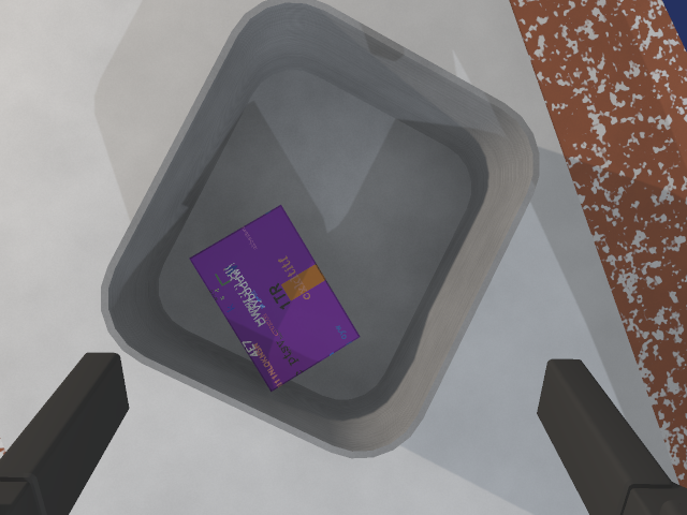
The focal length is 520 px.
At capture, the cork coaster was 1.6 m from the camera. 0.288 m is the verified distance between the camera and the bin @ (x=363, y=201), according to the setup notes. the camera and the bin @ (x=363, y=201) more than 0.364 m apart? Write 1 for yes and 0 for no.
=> 0
